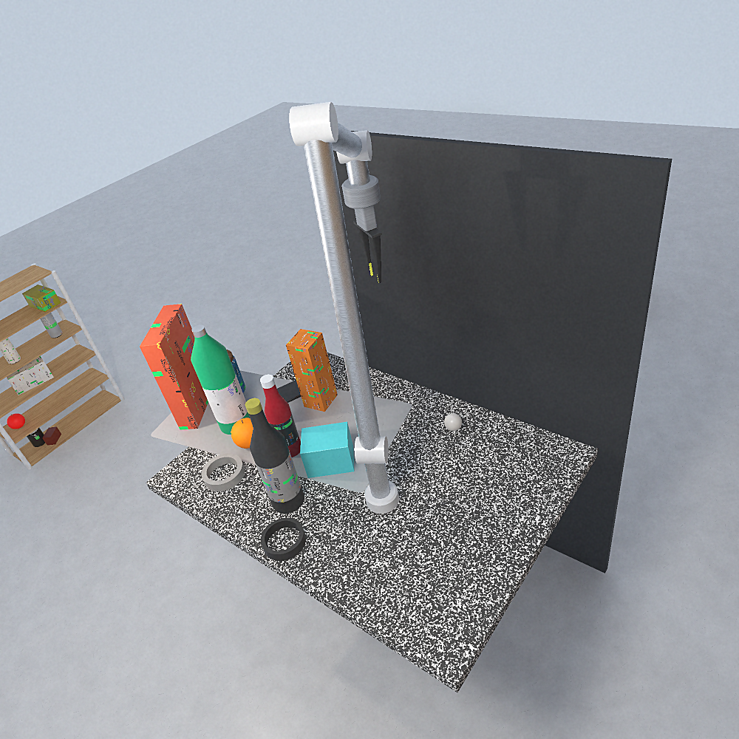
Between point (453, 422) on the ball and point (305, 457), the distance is 1.2 feet.
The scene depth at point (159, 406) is 9.7 feet.
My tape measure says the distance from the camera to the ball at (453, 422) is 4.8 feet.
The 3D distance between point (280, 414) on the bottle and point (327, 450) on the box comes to 0.5 feet.
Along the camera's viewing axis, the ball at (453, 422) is 4.8 feet out.
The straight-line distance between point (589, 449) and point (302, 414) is 2.4 feet.
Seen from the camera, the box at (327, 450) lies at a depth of 4.6 feet.
